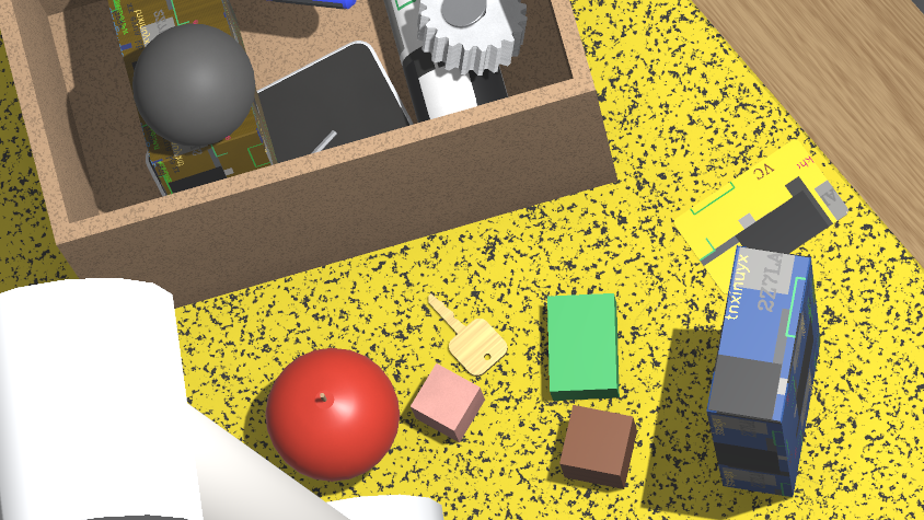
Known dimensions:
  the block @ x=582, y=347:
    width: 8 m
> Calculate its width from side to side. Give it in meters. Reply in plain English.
I think there's been a mix-up: it looks like 0.04 m, not 8 m.
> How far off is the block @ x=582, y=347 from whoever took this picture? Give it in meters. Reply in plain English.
I'd say 2.63 m.
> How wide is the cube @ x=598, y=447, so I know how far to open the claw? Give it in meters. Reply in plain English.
0.04 m wide.
